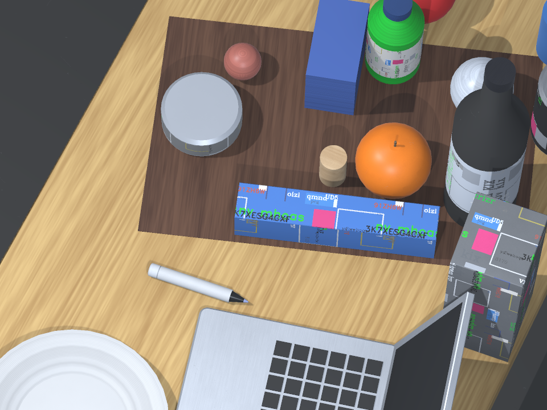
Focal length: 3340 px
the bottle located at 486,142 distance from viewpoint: 3.28 m
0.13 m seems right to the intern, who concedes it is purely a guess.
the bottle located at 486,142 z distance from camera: 3.28 m
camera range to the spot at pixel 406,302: 3.43 m
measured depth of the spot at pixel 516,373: 4.41 m
